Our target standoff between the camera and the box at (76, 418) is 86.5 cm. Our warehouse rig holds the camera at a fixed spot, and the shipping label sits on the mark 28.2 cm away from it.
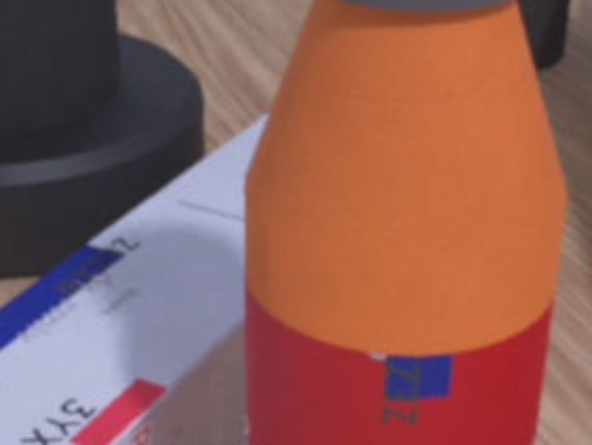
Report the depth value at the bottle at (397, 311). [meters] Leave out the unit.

0.169

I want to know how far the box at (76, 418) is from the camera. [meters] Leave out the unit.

0.235

